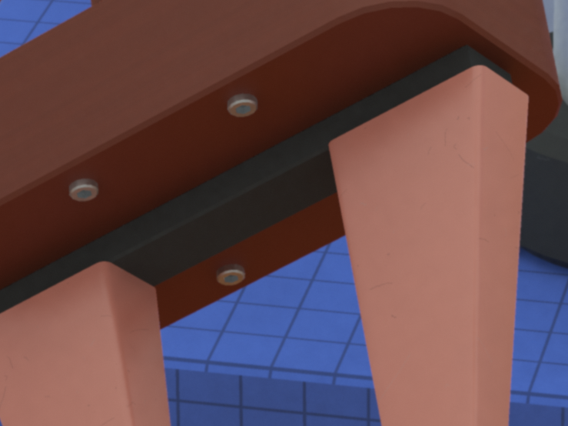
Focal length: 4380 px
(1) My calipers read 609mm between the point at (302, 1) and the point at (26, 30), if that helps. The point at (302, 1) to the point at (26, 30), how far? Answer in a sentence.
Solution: It comes to 609mm.
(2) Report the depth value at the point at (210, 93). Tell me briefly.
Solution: 872mm.
